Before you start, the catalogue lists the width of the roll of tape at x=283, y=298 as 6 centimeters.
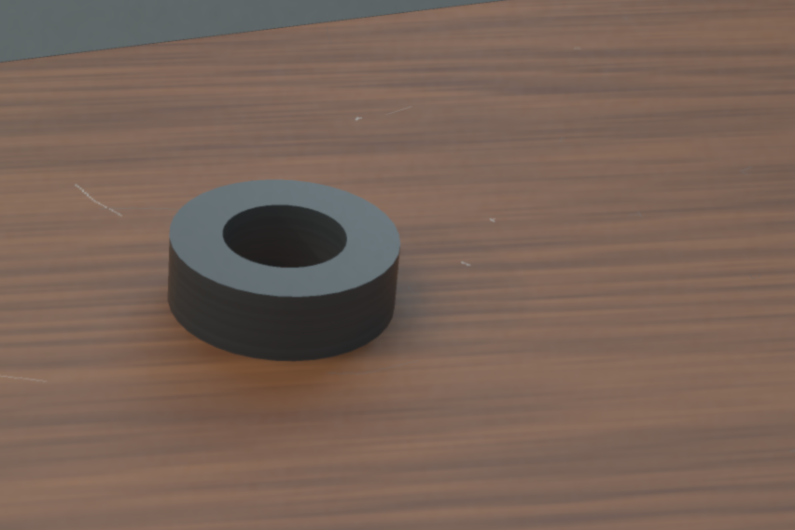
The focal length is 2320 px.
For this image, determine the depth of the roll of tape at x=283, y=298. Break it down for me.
True size = 6.0 cm (given)
Edges: (169, 265), (397, 275)
Size in the image = sqrt((397 - 169)^2 + (275 - 265)^2) = 228 px
Depth = focal length * true size / size in the image = 2320 * 6.0 / 228 = 61.1 cm
